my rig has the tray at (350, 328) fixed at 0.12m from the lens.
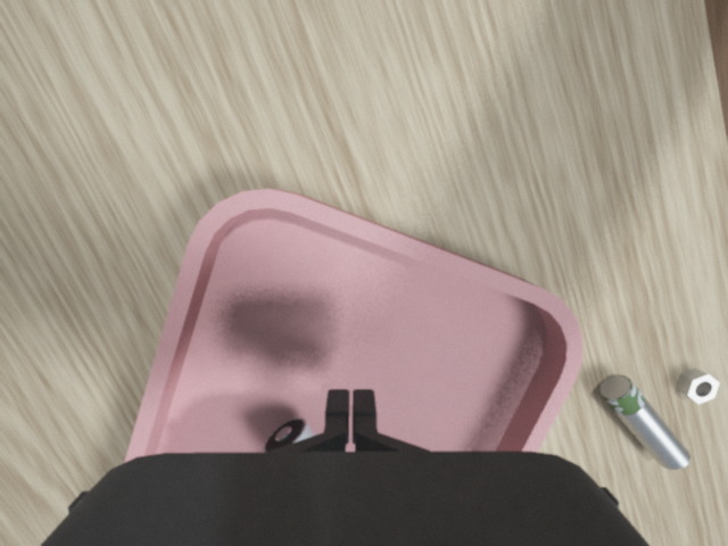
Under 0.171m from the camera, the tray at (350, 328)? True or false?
True.
